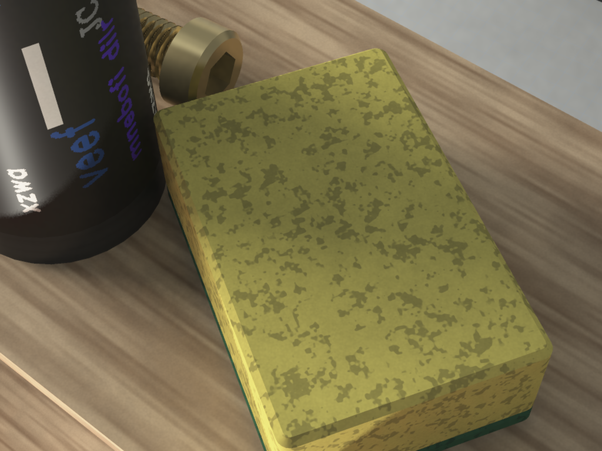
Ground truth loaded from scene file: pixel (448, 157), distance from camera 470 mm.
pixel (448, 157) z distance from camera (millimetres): 470
